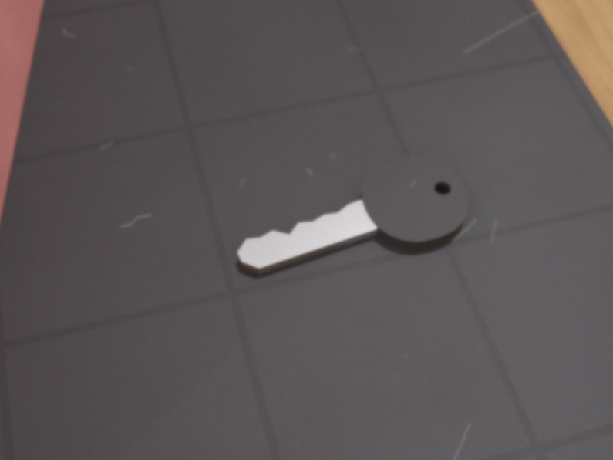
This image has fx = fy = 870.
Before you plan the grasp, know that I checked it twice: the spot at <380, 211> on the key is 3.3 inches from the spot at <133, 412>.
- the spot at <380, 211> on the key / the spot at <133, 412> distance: 3.3 inches
